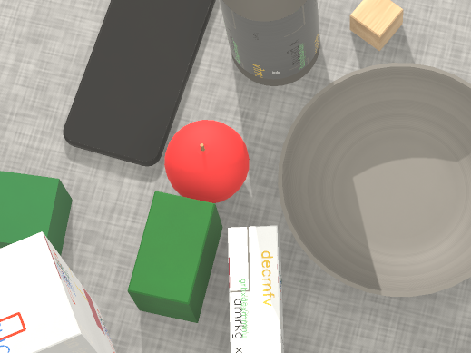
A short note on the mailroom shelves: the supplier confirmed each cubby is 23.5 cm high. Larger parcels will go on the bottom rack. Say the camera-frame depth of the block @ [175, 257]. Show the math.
Physical span ≈ 8.7 cm
Edge pixels: (160, 314), (190, 198)
Apparent span = √((190 - 160)² + (314 - 198)²) = 120 px
Focal length ≈ 1530 px
Distance = focal length · physical span / apparent span = 1530 · 8.7 / 120 = 110.9 cm
